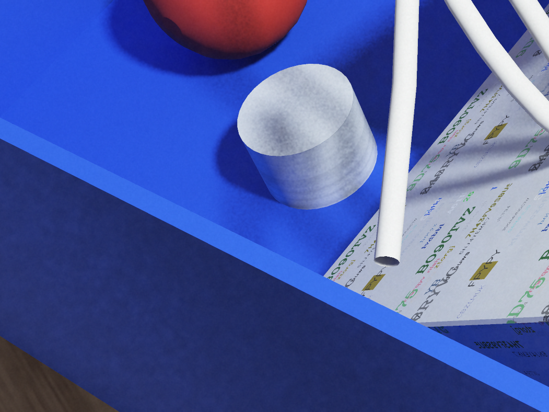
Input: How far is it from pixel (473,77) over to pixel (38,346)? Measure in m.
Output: 0.179 m
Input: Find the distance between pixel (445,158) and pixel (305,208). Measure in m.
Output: 0.091 m
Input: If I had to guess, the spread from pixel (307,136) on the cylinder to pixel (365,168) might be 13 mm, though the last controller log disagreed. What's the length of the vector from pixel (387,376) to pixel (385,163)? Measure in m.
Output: 0.076 m
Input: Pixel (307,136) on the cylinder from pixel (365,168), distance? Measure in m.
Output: 0.028 m
